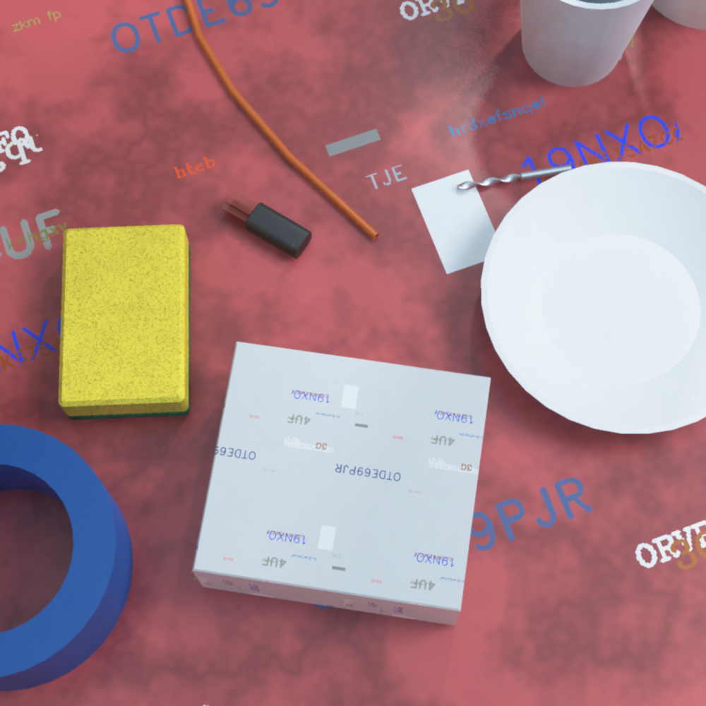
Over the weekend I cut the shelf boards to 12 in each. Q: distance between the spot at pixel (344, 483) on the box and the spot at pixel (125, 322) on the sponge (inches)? 5.3 in
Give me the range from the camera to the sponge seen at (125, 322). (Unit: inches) 26.9 in
